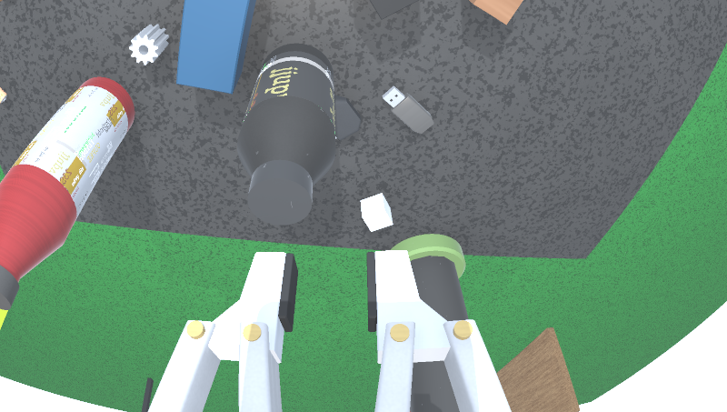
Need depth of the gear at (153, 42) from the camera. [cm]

21.5

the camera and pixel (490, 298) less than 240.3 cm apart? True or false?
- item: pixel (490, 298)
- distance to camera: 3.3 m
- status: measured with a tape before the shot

false

